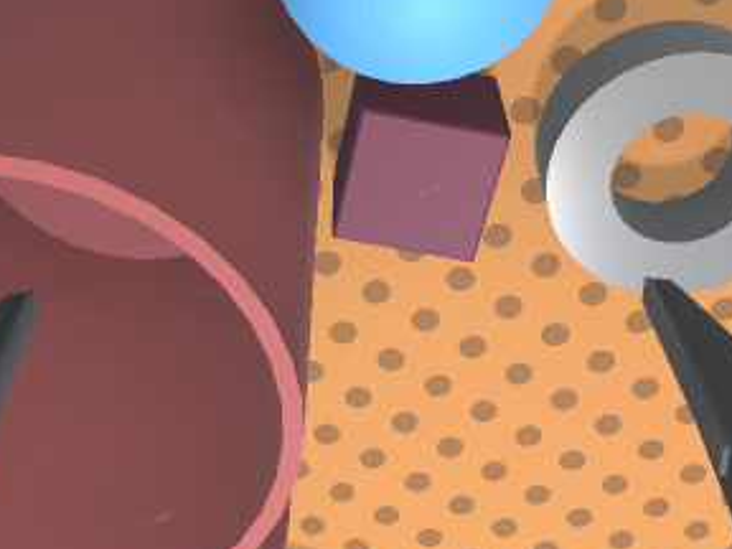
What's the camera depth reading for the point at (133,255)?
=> 281 mm
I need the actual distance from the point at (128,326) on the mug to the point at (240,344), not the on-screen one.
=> 36 mm
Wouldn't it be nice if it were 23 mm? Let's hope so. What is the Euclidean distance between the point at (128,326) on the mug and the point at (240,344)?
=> 36 mm
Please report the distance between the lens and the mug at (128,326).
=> 257 mm
